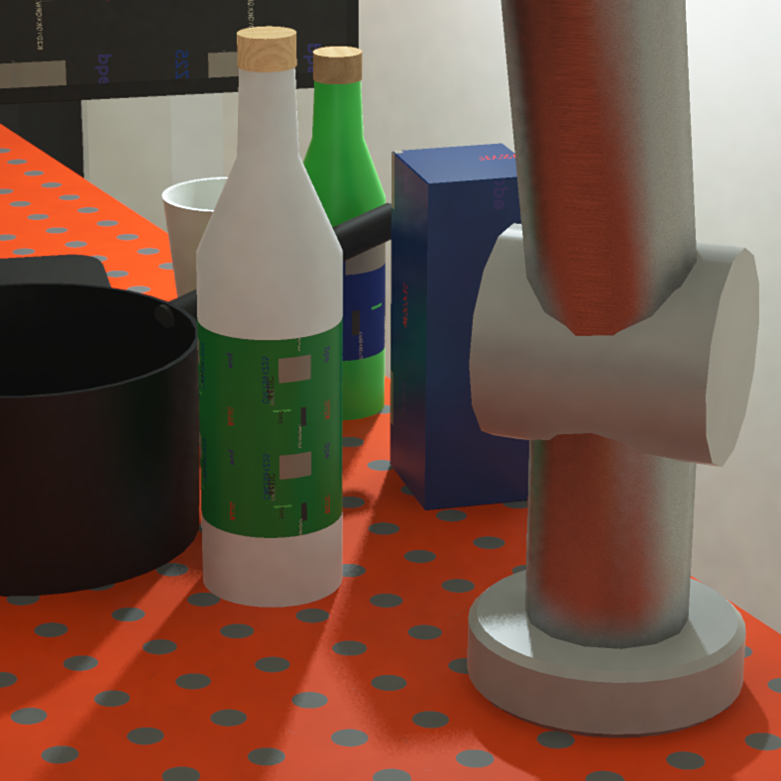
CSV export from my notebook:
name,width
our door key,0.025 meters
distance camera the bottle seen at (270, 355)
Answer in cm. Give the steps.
Physical size: about 7.4 cm
Edges: (197, 318), (340, 316)
Size in the image = sqrt((340 - 197)^2 + (318 - 316)^2) = 143 px
Focal length: about 2530 px
Depth = focal length * physical size / size in the image = 2530 * 7.4 / 143 = 130.9 cm
